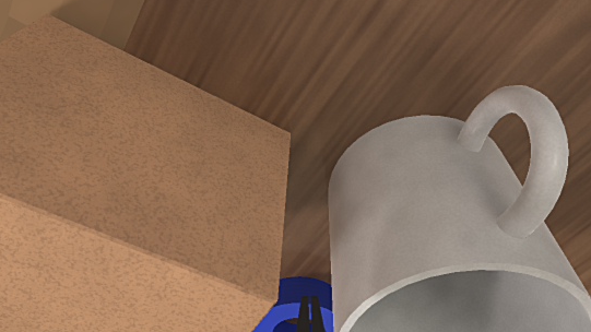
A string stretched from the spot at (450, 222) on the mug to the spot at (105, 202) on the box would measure 0.107 meters.
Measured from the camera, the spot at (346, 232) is 0.182 meters away.
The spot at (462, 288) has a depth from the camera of 0.229 meters.
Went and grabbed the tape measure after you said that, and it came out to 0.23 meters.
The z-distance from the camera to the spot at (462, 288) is 0.23 meters.
